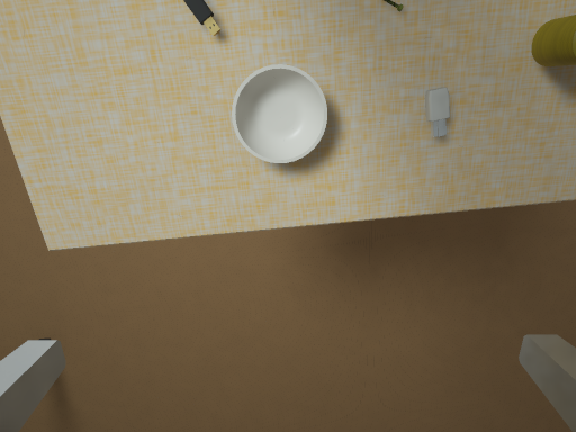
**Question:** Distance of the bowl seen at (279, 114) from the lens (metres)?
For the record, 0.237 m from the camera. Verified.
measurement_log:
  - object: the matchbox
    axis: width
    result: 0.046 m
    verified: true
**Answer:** 0.237

